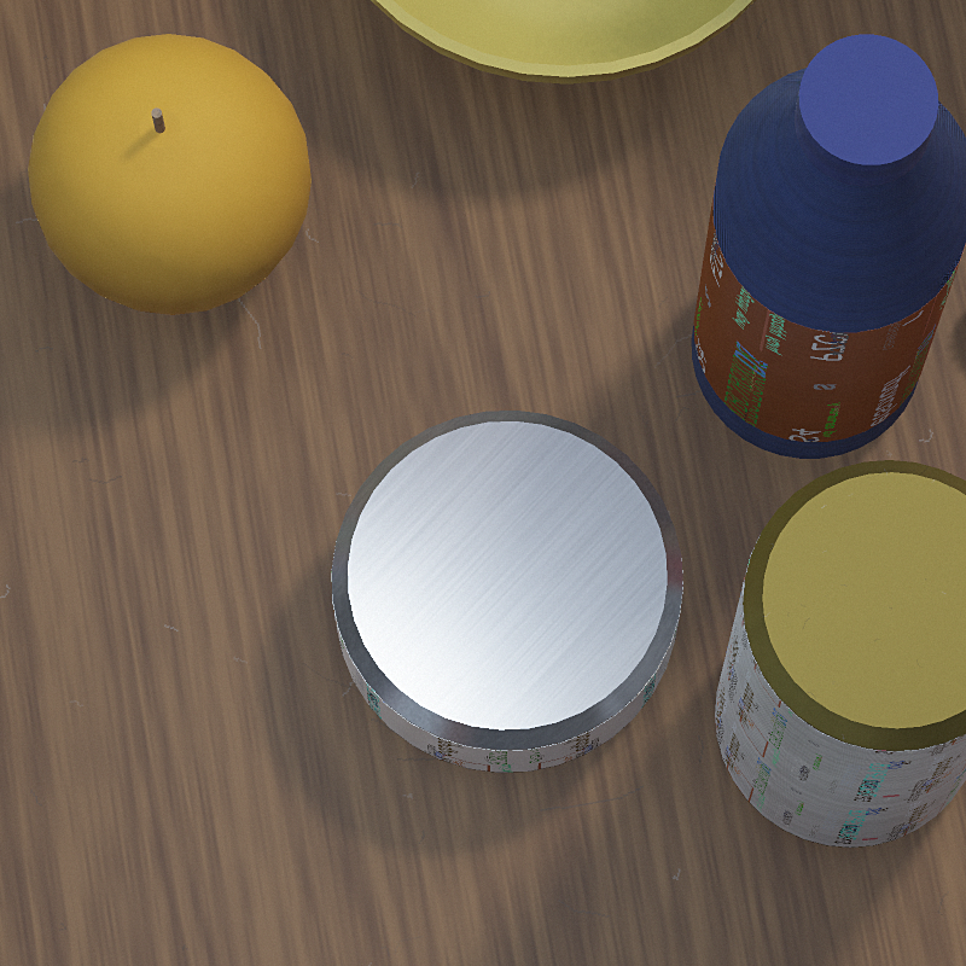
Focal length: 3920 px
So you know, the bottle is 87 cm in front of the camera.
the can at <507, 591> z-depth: 94.7 cm
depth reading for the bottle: 87 cm
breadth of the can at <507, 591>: 8.4 cm
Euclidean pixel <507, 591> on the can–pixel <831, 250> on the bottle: 13.4 cm
